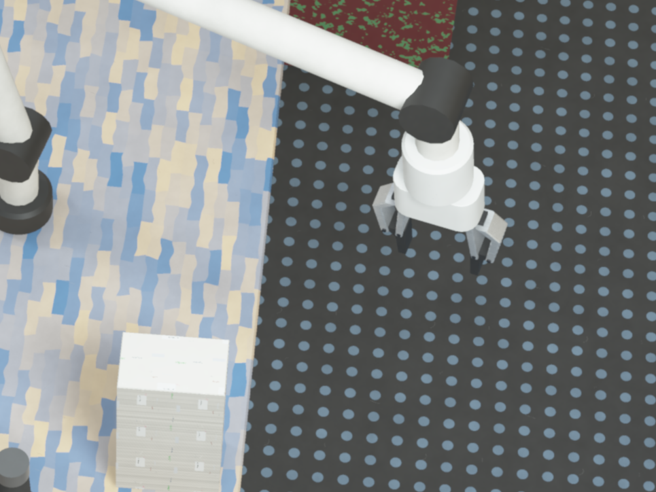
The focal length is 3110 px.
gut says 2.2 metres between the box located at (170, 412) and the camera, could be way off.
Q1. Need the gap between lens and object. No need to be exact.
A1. 2.9 metres

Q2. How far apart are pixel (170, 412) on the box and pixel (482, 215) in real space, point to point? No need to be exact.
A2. 0.3 metres

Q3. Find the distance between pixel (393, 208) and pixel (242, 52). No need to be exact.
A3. 0.4 metres

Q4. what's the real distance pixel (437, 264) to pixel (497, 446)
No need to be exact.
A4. 0.3 metres

